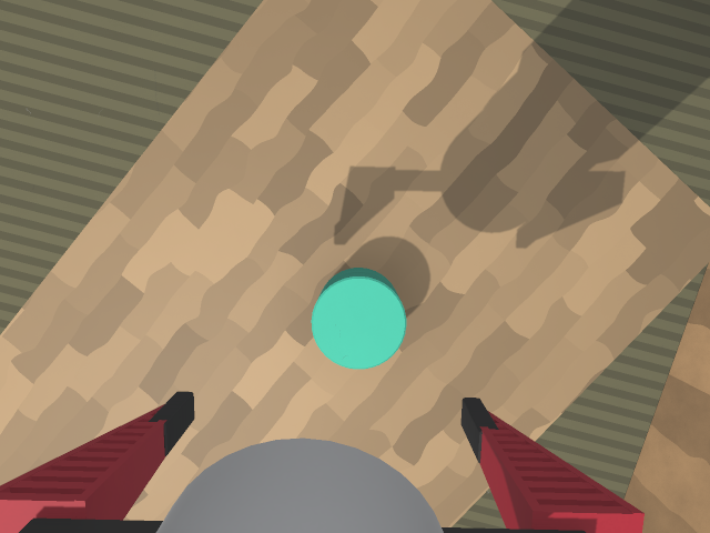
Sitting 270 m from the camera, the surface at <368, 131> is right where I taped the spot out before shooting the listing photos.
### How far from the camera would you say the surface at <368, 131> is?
That 270 m doesn't fit this picture. I'd estimate 268 mm.

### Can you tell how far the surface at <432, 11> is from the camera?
About 260 mm.

